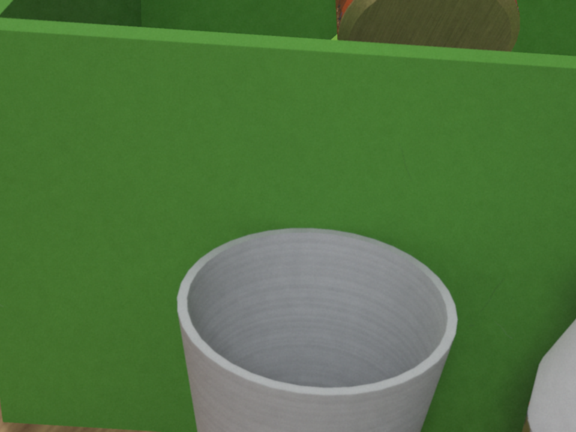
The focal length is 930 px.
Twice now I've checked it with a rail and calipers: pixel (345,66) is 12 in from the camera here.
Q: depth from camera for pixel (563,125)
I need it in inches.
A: Approx. 12.3 in
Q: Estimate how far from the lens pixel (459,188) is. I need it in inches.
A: Approx. 12.9 in
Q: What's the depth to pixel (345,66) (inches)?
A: 12 in
